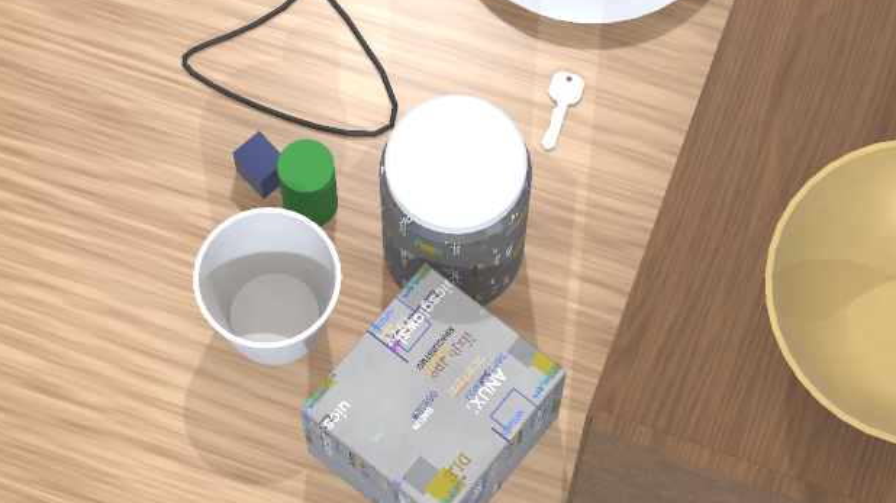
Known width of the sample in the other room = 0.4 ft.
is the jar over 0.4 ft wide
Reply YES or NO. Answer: NO
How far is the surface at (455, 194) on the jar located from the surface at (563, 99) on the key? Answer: about 0.7 ft
